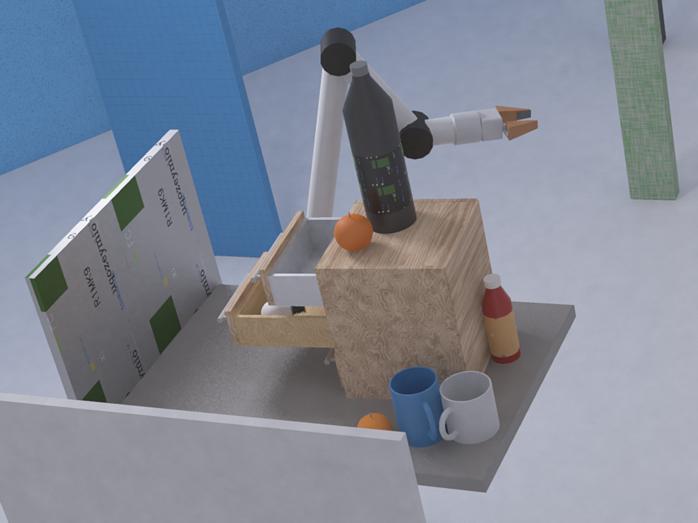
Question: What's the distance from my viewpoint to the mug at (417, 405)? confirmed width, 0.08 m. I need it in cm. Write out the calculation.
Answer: Real size ≈ 8.0 cm, as given
Edge pixels: (395, 412), (441, 401)
Apparent size = √((441 − 395)² + (412 − 401)²) = 47 px
Focal length ≈ 1670 px
Depth = focal length × real size / apparent size = 1670 × 8.0 / 47 = 284.3 cm
